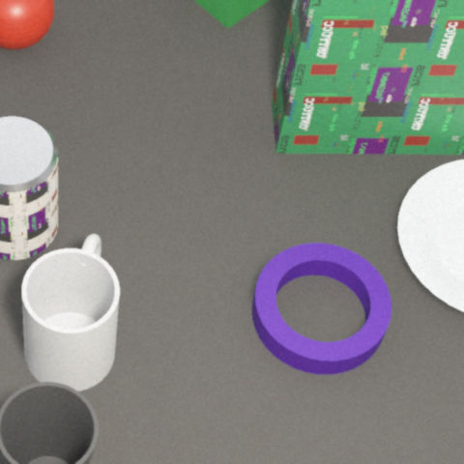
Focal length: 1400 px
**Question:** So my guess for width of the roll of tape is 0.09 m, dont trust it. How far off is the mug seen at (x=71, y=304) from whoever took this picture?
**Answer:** 1.131 m

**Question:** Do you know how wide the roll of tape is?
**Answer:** 0.107 m

